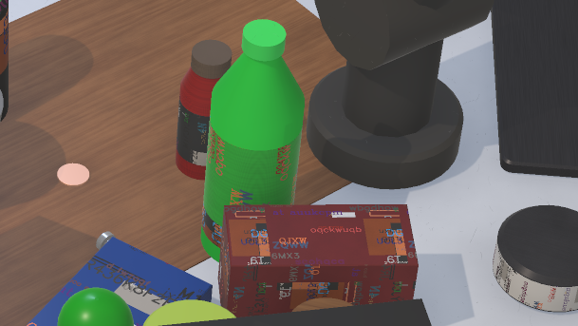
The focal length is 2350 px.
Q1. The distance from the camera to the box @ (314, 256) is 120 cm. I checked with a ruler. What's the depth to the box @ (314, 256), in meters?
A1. 1.2

